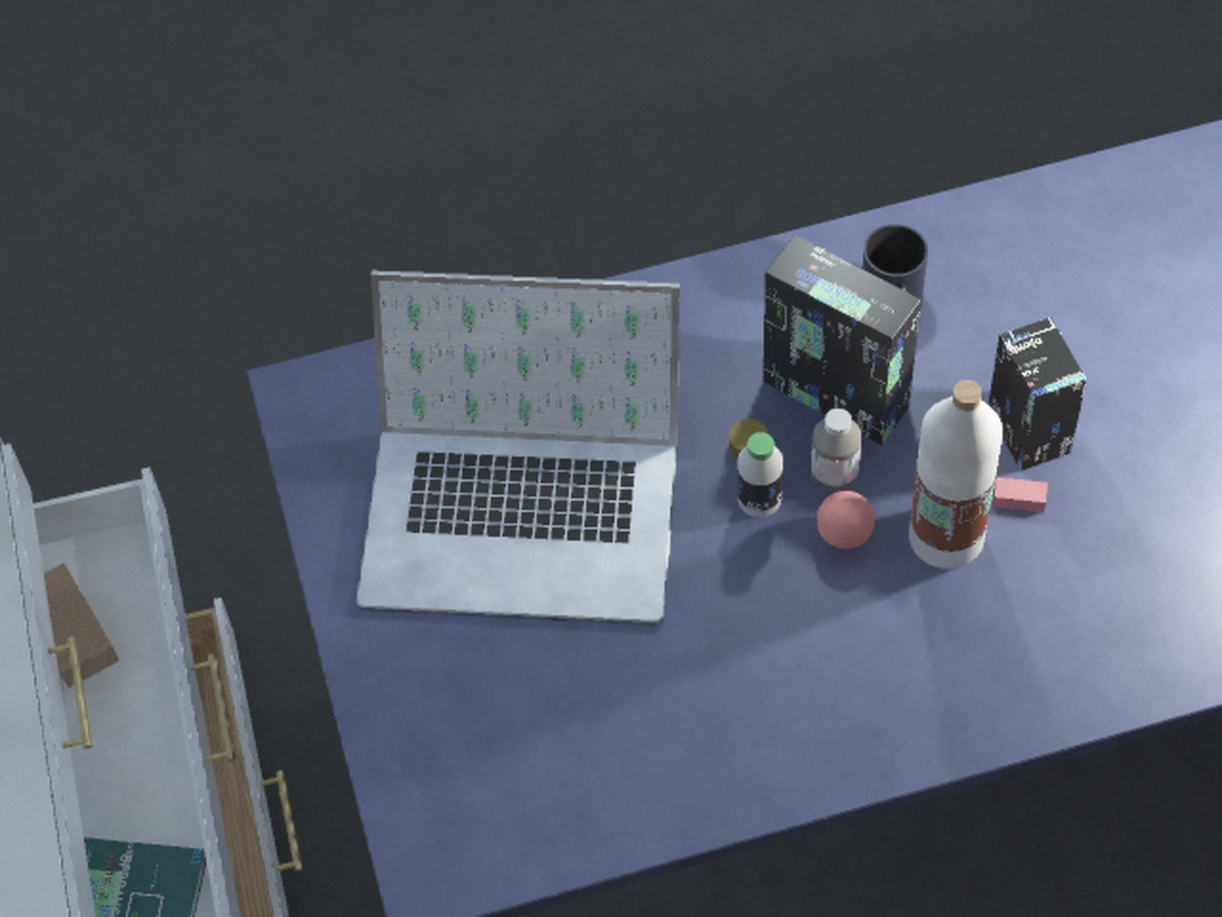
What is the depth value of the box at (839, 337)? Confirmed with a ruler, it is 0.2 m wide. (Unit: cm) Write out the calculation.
Real size: about 20.0 cm (given)
Edges: (764, 301), (911, 378)
Size in the image = sqrt((911 - 764)^2 + (378 - 301)^2) = 166 px
Focal length: about 2580 px
Distance from the camera = focal length * real size / size in the image = 2580 * 20.0 / 166 = 310.8 cm
